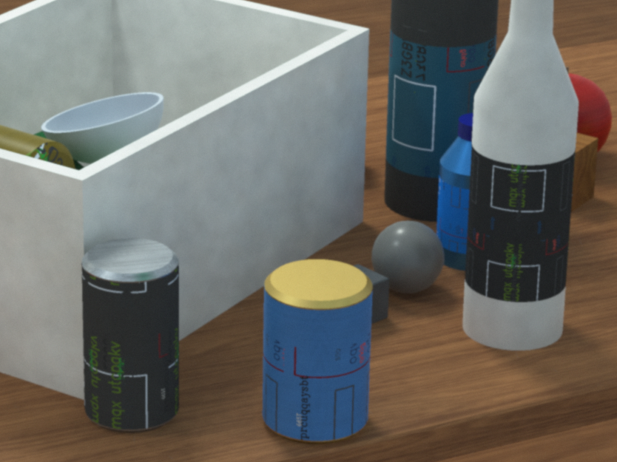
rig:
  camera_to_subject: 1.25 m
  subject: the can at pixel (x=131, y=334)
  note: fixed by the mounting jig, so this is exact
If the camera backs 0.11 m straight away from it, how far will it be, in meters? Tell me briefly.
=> That would be 1.36 m.
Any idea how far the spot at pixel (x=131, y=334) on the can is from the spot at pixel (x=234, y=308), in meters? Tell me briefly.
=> 0.17 m
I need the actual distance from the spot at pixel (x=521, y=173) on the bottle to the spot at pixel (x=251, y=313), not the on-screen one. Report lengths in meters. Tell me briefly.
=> Straight line: 0.19 m.
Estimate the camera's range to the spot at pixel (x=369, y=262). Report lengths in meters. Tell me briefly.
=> 1.48 m from the camera.
